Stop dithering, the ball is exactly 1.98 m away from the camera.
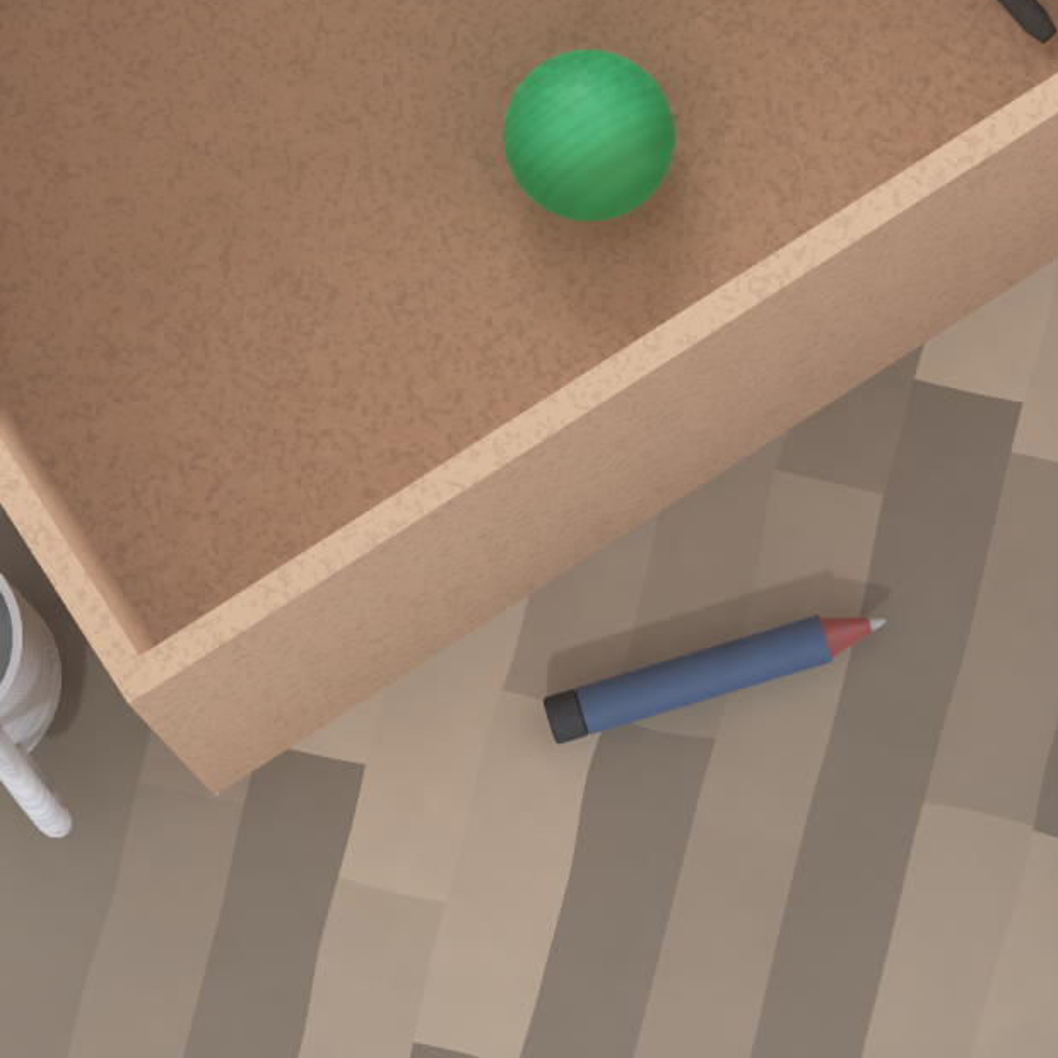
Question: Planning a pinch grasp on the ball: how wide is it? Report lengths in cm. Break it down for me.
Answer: Depth: about 198.0 cm (as stated)
Endpoints: (503, 135), (674, 135)
Size in the image = 674 - 503 = 171 px
Focal length: about 7440 px
Physical size = depth * size in the image / focal length = 198.0 * 171 / 7440 = 4.6 cm
